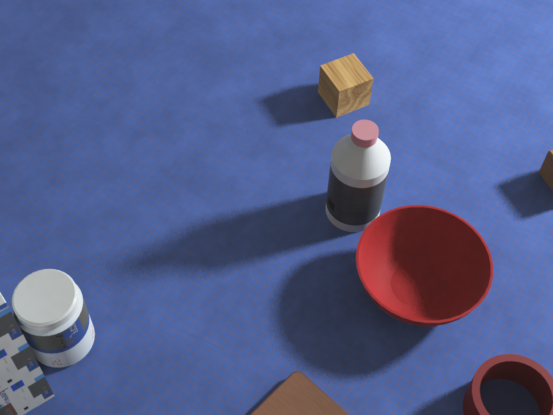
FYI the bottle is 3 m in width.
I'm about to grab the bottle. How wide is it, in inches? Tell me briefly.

It looks closer to 3 inches, so I'd double-check that 3 m.

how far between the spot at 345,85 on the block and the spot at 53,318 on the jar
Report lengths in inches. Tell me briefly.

approx 20 inches

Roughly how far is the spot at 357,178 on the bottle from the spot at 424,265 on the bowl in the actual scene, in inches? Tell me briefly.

Just about 6 inches.

